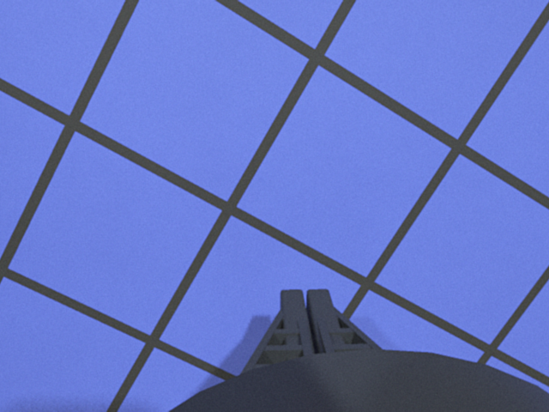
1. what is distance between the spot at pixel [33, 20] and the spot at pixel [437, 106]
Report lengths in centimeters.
10.3 cm
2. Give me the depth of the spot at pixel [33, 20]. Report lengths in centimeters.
11.3 cm
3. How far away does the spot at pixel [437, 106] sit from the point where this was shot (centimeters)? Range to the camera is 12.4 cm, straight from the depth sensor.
12.4 cm
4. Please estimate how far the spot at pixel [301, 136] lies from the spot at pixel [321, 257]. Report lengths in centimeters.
3.4 cm
